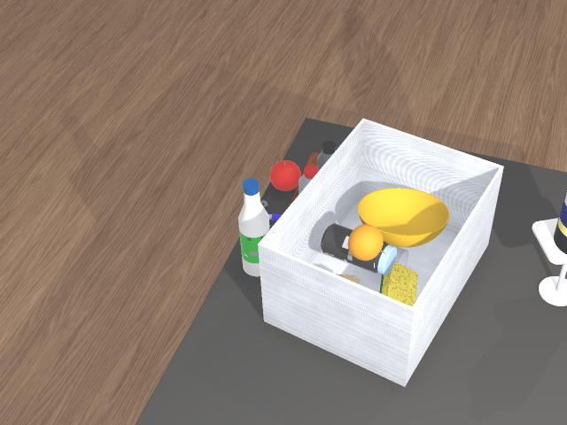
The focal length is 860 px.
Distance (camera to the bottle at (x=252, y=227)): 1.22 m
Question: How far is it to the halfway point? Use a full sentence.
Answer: That comes to 0.61 m.

